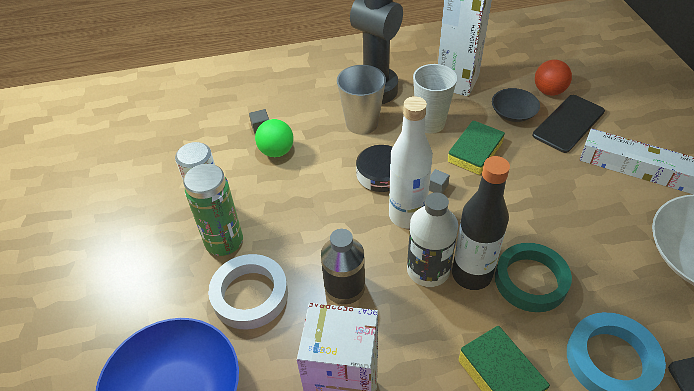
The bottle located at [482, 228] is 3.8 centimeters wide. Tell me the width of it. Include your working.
Physical span = 3.8 cm (your figure)
Answer: 3.8 cm
